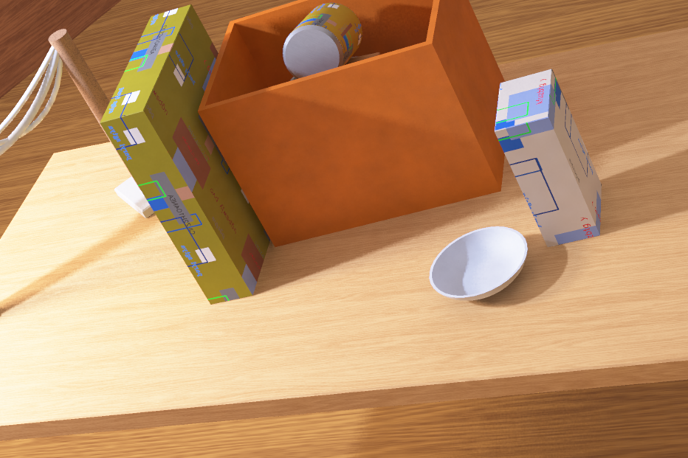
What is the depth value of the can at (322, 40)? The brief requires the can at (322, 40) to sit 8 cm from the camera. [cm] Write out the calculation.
Actual size ≈ 7.2 cm
Endpoints: (301, 21), (344, 65)
Size in pixels = √((344 - 301)² + (65 - 21)²) = 62 px
Focal length ≈ 1640 px
Depth = focal length × actual size / size in pixels = 1640 × 7.2 / 62 = 190.5 cm
